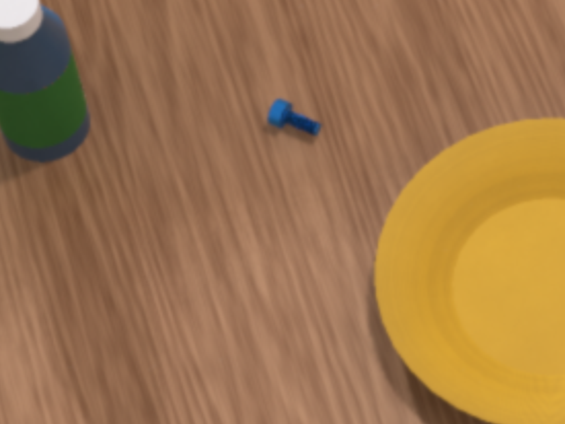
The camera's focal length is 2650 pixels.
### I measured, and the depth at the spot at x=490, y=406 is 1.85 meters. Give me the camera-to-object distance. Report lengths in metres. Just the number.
1.85

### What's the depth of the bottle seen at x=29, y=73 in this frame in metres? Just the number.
1.91

